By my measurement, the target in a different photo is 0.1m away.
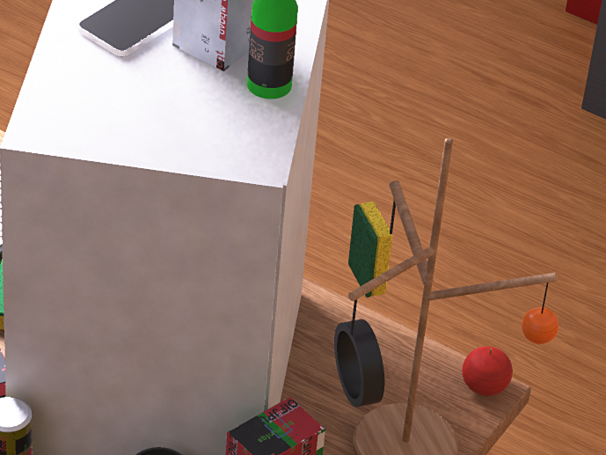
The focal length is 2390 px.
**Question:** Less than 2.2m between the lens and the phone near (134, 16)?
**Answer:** No

